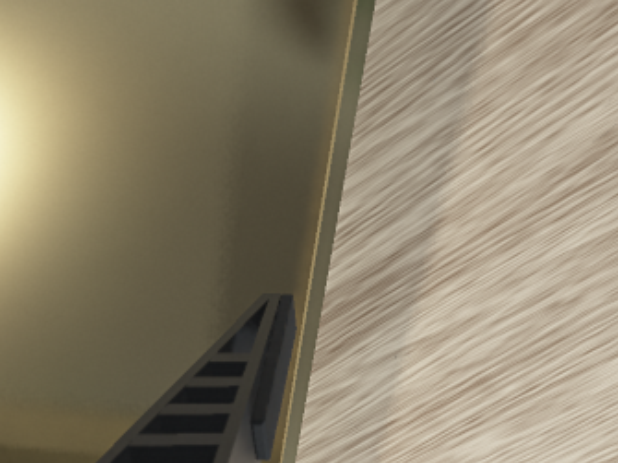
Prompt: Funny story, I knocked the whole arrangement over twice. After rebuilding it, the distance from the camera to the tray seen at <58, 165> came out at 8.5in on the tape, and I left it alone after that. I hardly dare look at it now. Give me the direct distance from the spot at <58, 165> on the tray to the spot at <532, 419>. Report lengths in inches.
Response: 7.2in

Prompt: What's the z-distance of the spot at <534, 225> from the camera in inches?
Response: 8.6in

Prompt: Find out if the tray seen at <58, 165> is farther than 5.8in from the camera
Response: yes

